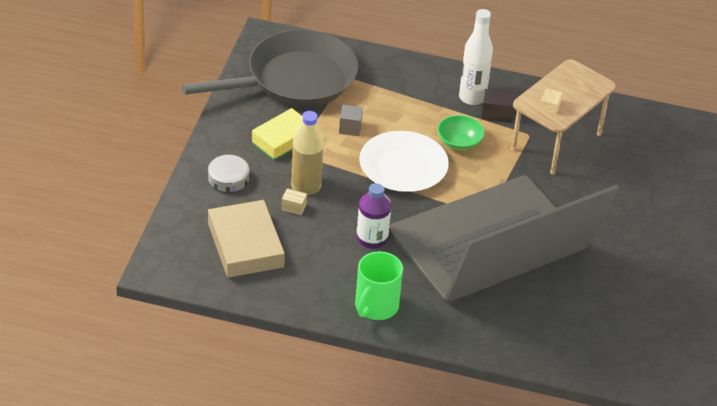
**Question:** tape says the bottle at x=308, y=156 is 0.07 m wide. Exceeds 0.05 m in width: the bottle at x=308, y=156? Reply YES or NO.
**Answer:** YES

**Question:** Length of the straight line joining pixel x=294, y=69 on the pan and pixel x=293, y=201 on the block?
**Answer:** 0.52 m

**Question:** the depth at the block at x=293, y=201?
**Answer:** The depth is 4.41 m.

